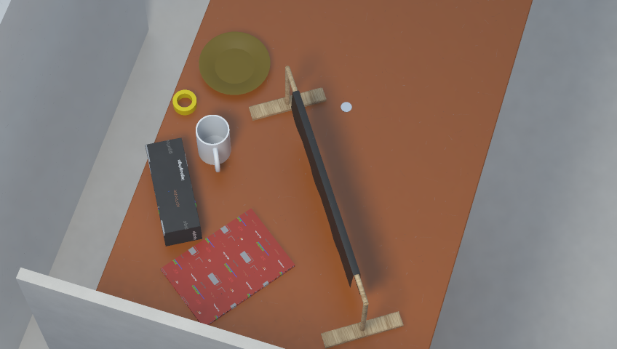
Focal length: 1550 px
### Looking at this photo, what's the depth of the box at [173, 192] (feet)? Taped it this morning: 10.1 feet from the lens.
10.1

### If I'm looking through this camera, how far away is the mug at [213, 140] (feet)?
10.5

